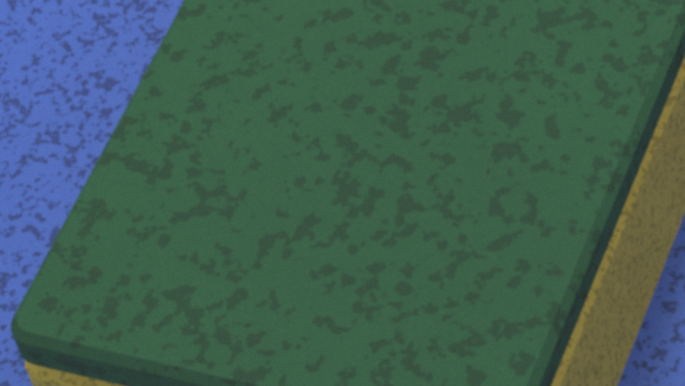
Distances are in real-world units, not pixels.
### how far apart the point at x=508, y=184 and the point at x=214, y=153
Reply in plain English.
Between the point at x=508, y=184 and the point at x=214, y=153, the distance is 3.5 centimetres.

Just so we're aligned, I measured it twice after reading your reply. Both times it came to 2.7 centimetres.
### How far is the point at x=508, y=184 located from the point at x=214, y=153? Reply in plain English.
Taking depth into account, the point at x=508, y=184 and the point at x=214, y=153 are 2.7 centimetres apart.

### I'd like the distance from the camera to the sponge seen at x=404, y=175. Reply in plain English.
The camera sees the sponge seen at x=404, y=175 at a depth of 27.2 centimetres.

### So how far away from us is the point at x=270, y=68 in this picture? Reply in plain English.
Relative to the camera, the point at x=270, y=68 sits at a depth of 28.2 centimetres.

